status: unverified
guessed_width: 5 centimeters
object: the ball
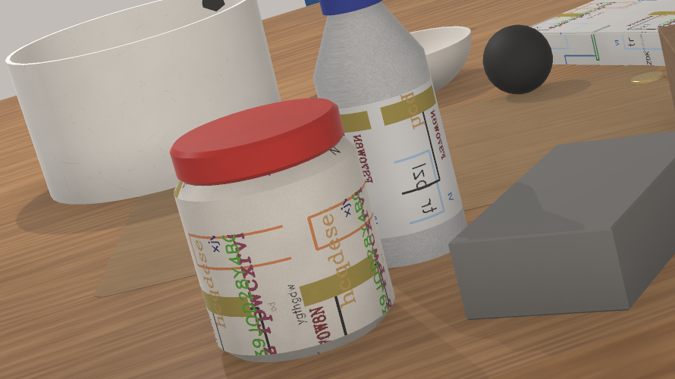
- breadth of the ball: 4.2 centimeters
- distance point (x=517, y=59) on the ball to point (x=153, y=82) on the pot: 22.3 centimeters
